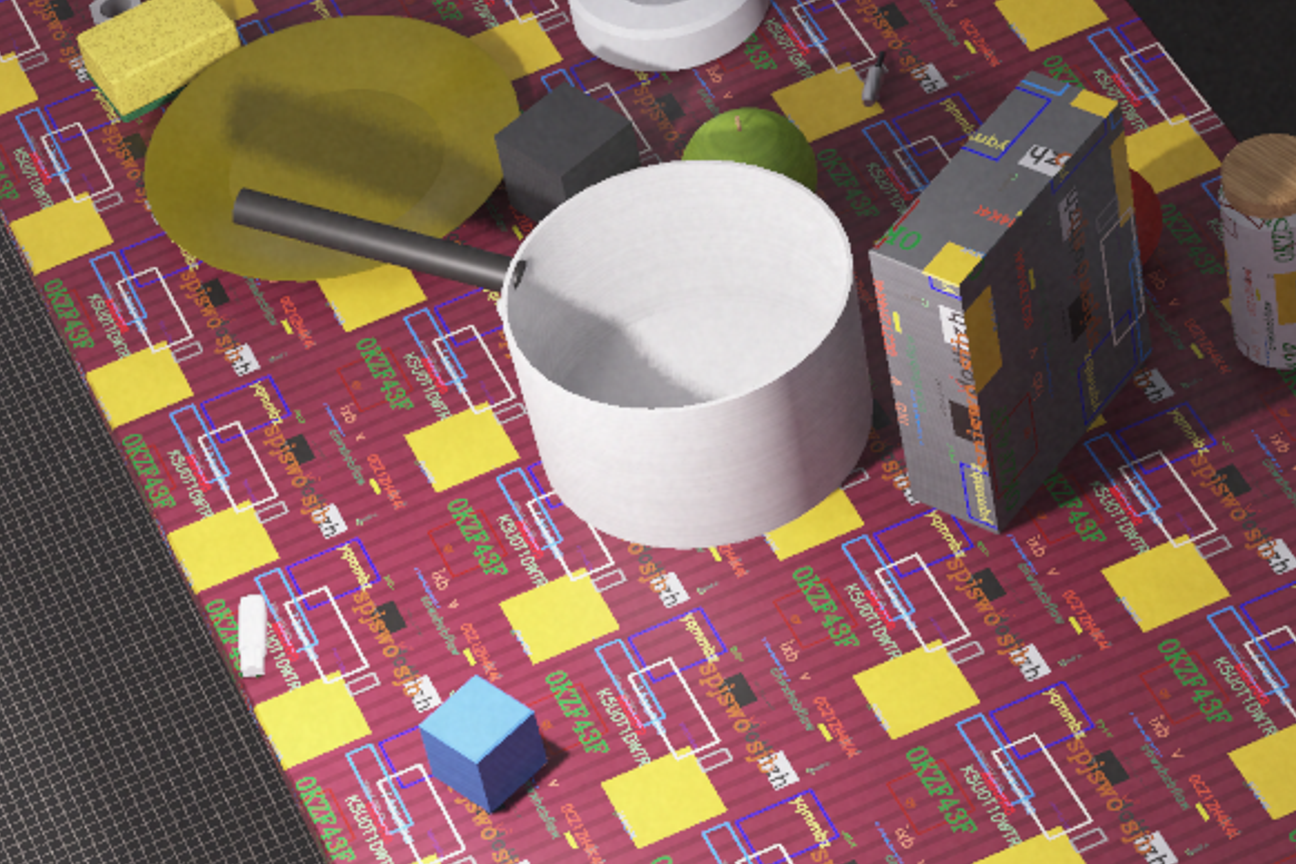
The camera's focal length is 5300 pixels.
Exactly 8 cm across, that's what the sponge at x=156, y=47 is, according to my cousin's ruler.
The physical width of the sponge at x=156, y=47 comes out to 8 cm.
